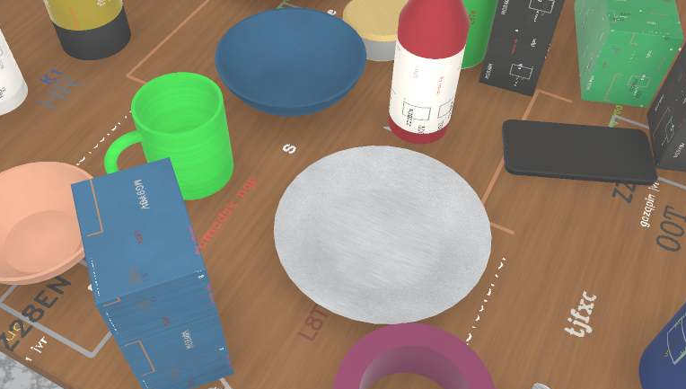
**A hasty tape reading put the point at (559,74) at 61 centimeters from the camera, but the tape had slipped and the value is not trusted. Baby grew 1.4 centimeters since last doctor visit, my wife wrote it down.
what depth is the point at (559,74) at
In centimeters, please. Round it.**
72

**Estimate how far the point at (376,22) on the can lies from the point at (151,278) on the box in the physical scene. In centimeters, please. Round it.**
43

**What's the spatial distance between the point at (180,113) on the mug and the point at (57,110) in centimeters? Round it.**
15

